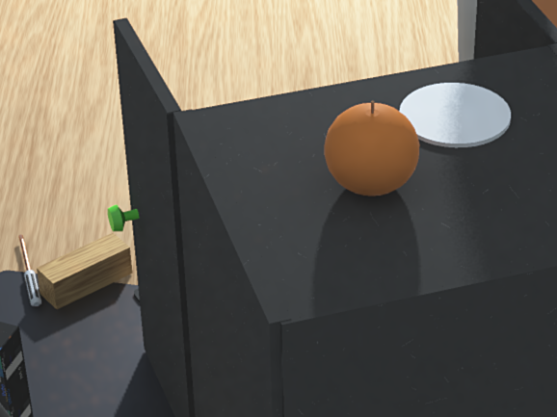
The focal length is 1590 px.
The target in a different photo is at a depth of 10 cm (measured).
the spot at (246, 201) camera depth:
126 cm
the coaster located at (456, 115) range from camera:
134 cm
